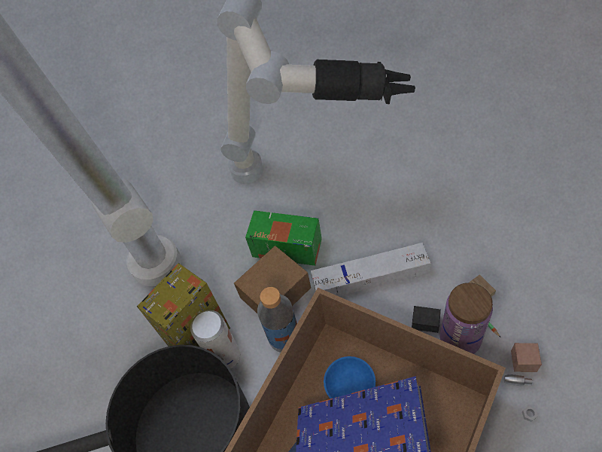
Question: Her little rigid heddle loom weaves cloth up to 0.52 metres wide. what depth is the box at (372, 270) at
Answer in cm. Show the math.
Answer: Actual span ≈ 20.7 cm
Edge pixels: (314, 286), (428, 257)
Apparent span = √((428 - 314)² + (286 - 257)²) = 118 px
Focal length ≈ 600 px
Depth = focal length · actual span / apparent span = 600 · 20.7 / 118 = 105.3 cm
